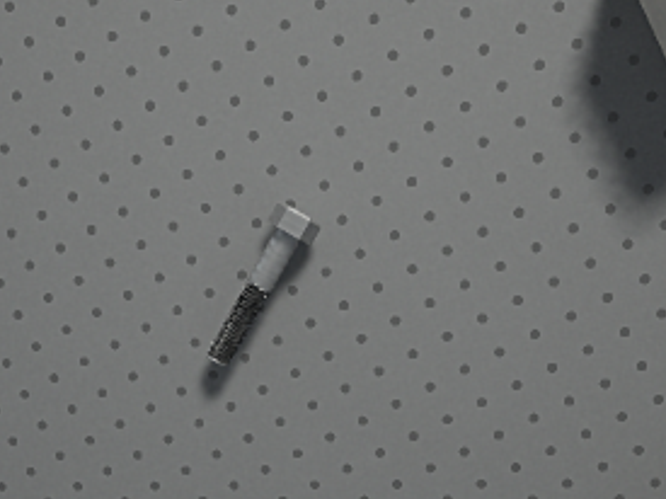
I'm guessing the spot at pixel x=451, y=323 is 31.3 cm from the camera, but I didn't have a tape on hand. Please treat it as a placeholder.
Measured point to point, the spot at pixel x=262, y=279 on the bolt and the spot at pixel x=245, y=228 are 1.9 cm apart.
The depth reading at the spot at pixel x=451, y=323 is 23.1 cm.
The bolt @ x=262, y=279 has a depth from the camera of 21.9 cm.
